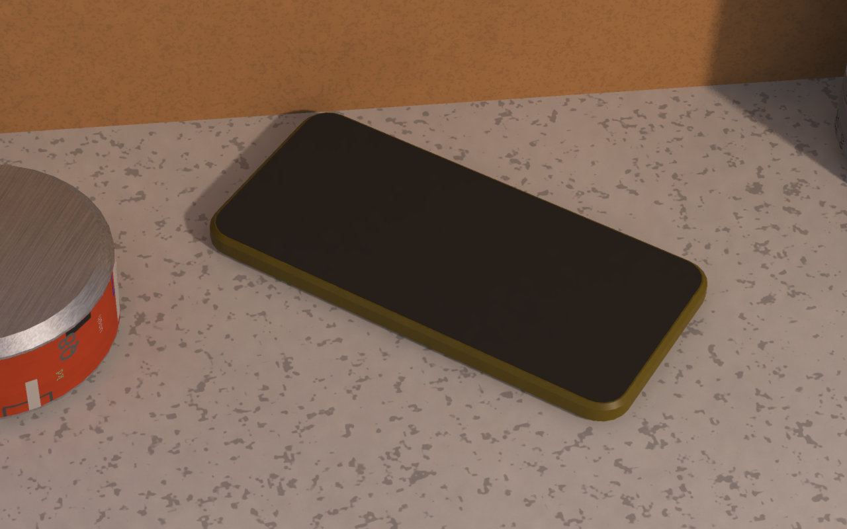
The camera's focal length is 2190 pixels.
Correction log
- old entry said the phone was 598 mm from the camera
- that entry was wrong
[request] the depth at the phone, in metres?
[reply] 0.706 m.
